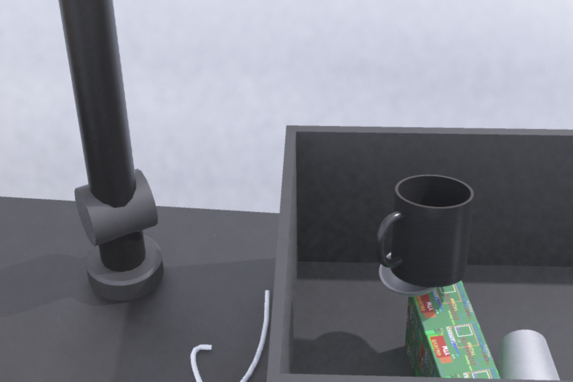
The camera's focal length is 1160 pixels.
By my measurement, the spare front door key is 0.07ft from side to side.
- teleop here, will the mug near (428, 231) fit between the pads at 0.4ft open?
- Yes.
